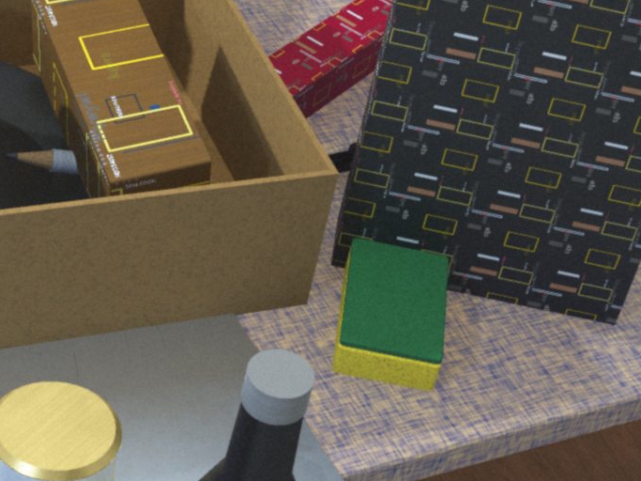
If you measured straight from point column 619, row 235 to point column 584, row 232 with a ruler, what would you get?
2.5 centimeters
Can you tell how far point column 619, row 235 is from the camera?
127.2 centimeters
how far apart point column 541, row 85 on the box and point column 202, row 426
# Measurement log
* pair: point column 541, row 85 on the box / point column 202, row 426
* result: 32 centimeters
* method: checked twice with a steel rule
32 centimeters
